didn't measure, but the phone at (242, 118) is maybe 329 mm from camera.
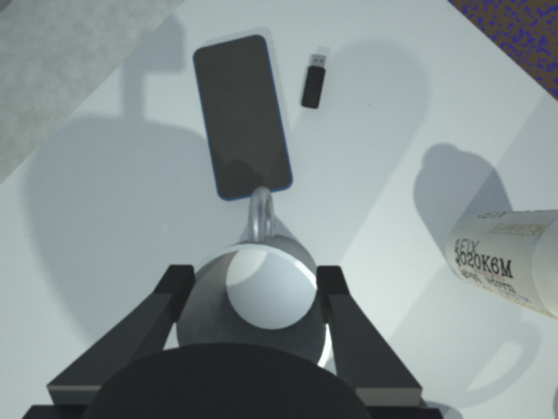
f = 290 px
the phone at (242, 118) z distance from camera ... 263 mm.
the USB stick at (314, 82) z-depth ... 257 mm.
